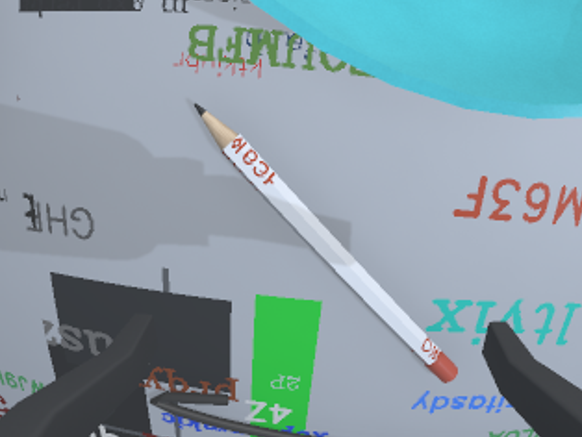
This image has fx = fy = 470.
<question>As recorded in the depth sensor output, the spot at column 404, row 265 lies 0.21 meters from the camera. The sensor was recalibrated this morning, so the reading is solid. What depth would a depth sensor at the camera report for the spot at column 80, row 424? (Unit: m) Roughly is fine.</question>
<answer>That's 0.11 meters.</answer>
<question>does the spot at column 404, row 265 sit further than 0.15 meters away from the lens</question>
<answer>Yes</answer>
